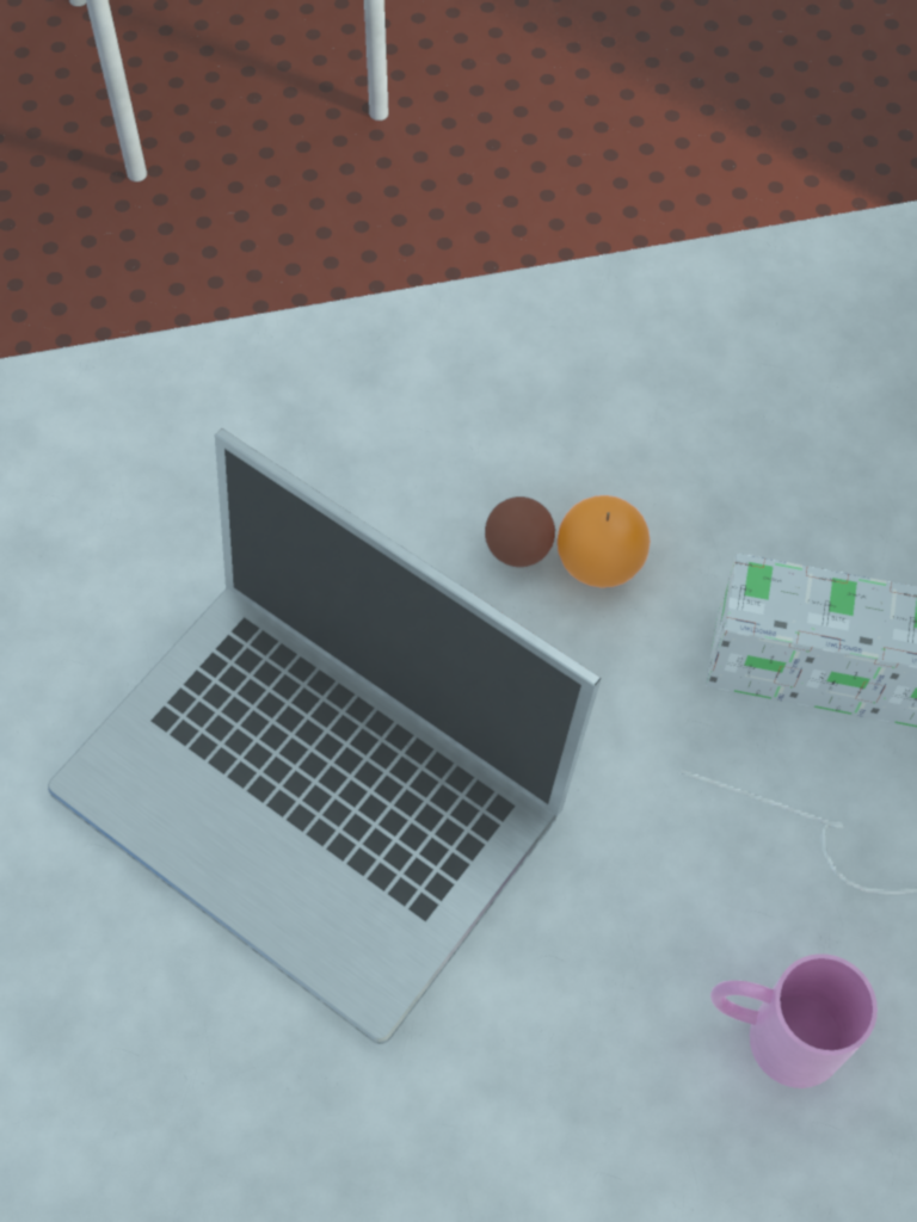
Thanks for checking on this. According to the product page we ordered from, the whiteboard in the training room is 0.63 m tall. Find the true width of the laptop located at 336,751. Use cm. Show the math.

Distance from the camera ≈ 127.7 cm
Edge pixels: (169, 650), (512, 876)
Size in the image = sqrt((512 - 169)^2 + (876 - 650)^2) = 411 px
Focal length ≈ 1690 px
Physical size = distance from the camera * size in the image / focal length = 127.7 * 411 / 1690 = 31.1 cm
